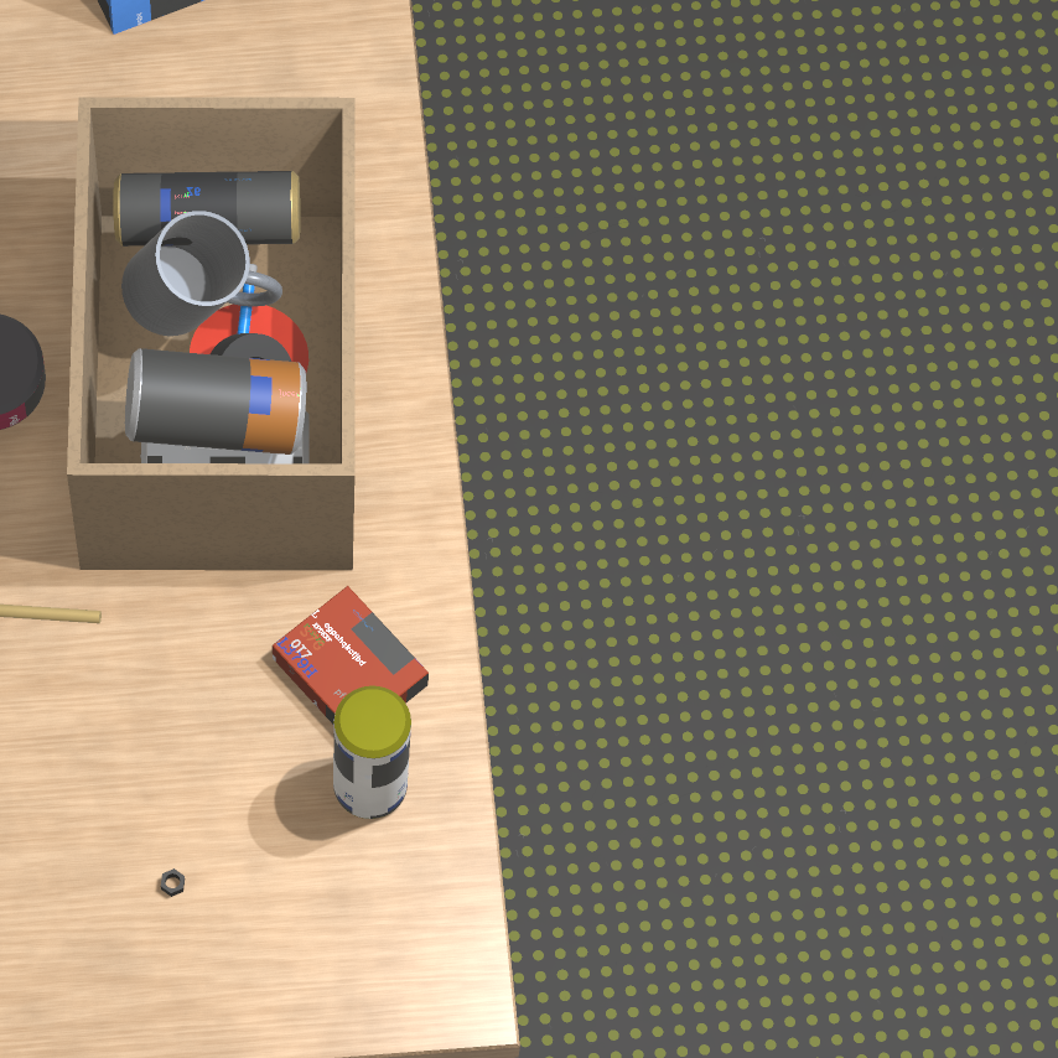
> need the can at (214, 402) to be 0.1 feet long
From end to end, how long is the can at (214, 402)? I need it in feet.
About 0.4 feet, I think.
